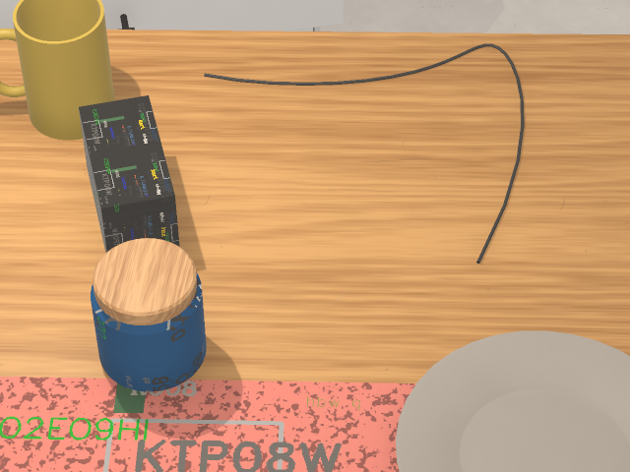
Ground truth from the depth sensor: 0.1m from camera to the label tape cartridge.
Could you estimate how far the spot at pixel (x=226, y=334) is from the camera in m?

Approximately 1.43m

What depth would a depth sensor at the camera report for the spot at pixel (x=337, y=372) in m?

Approximately 1.4m

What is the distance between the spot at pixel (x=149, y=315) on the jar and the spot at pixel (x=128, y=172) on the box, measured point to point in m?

Approximately 0.17m

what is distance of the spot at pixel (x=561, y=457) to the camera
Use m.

Approximately 1.34m

